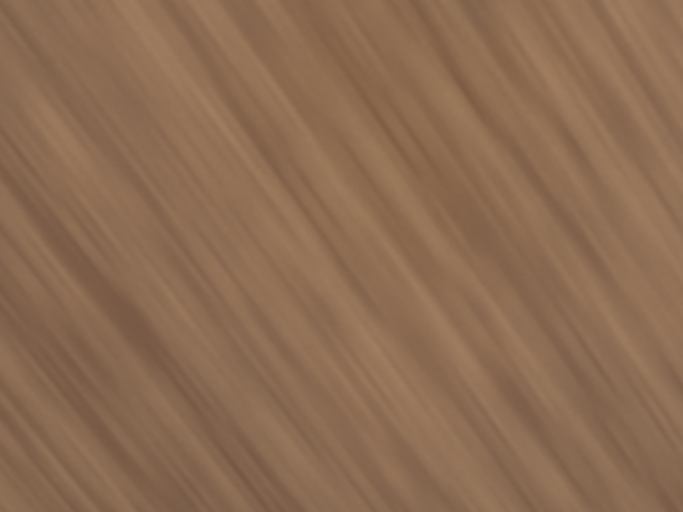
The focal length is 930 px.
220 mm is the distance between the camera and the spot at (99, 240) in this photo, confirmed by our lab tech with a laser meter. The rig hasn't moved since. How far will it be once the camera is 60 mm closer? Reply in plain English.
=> It works out to 160 mm.
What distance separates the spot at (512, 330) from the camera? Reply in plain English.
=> It's 219 mm away.
